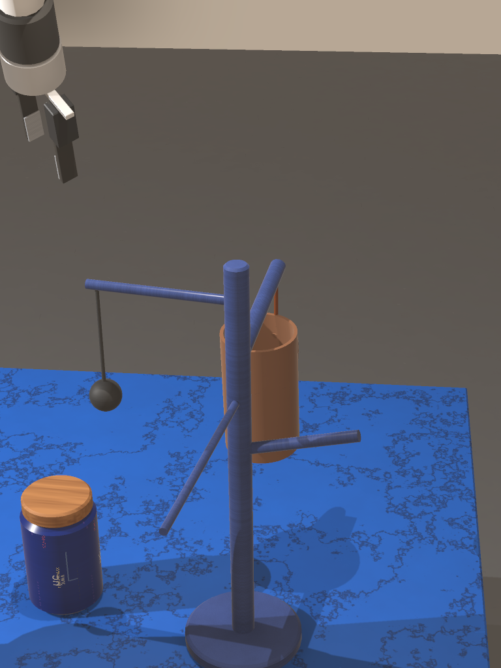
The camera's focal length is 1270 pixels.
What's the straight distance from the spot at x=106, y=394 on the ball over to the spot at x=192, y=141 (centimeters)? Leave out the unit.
322
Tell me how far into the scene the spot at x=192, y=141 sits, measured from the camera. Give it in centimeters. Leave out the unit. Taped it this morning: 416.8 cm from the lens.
416.8
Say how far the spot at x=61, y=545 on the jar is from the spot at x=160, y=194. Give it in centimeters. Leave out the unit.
273.5
